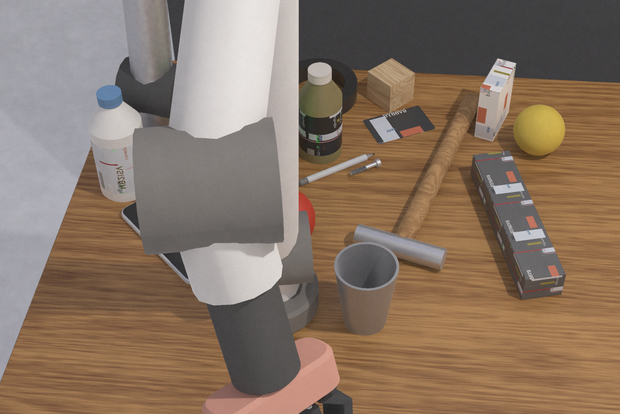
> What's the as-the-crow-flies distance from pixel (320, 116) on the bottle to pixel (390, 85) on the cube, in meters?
Estimated: 0.148 metres.
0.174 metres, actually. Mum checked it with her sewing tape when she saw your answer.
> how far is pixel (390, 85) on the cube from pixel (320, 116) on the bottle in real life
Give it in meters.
It comes to 0.174 metres.
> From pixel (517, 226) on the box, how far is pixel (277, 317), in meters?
0.71 metres
